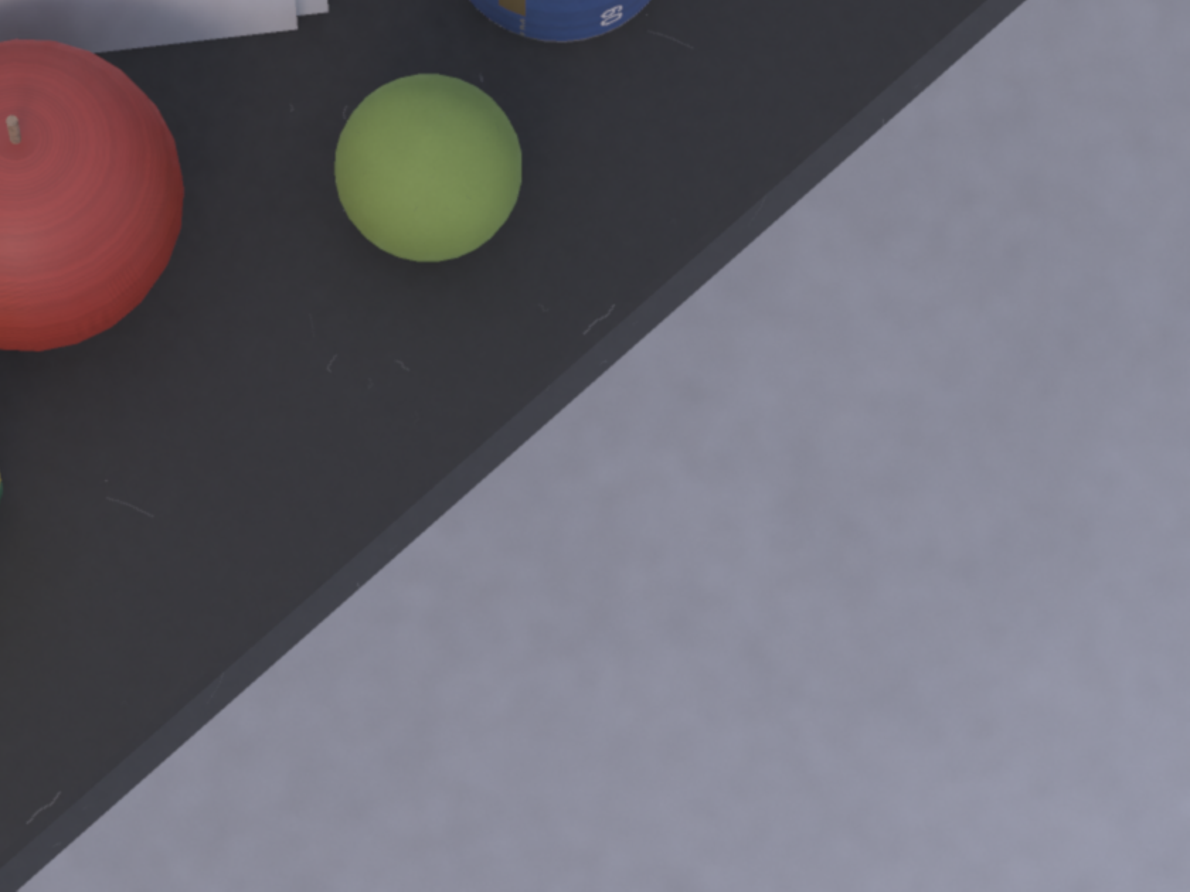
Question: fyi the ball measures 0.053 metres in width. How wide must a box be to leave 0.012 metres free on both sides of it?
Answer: 0.077 metres

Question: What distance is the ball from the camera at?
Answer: roughly 1.424 metres

